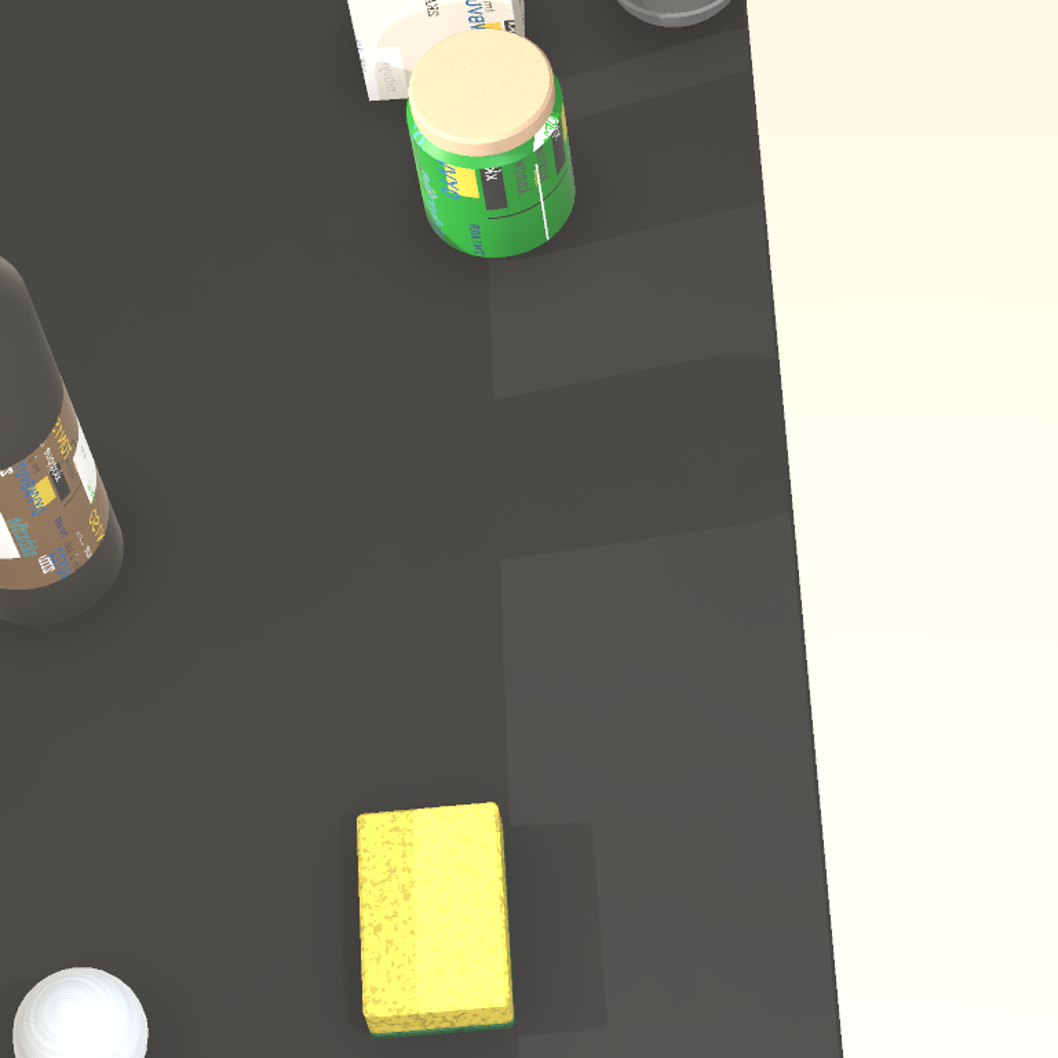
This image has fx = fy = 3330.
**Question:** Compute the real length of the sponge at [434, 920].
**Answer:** 0.11 m.

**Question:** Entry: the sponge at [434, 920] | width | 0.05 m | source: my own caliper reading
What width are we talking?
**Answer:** 0.05 m.

